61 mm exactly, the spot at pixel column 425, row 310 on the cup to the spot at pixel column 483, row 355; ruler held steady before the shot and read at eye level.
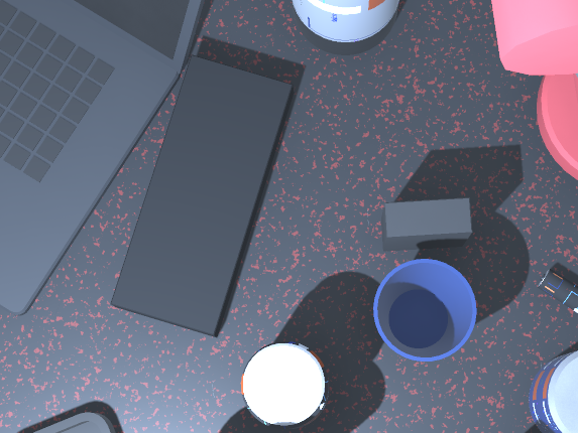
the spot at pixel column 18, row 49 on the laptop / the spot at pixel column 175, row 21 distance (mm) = 144
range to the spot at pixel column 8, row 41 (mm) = 1190
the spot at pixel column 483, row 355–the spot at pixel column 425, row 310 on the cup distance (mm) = 61
